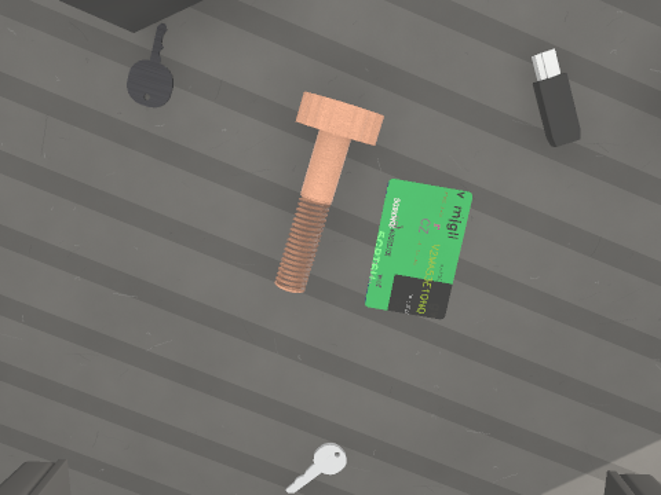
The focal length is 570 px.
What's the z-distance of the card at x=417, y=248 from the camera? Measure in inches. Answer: 14.6 inches, roughly.
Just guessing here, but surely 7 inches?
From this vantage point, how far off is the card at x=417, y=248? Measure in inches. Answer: 14.6 inches or so.
